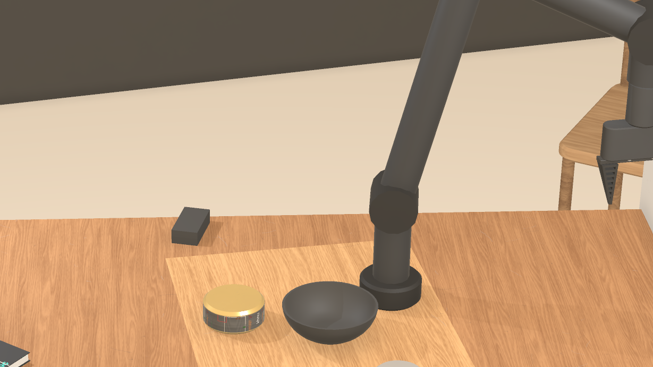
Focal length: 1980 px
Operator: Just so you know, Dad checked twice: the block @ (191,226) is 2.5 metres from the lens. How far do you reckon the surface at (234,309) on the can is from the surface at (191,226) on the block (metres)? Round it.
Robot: 0.2 metres
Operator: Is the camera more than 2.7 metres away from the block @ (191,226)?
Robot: no
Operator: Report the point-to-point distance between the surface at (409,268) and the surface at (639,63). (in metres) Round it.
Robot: 0.4 metres
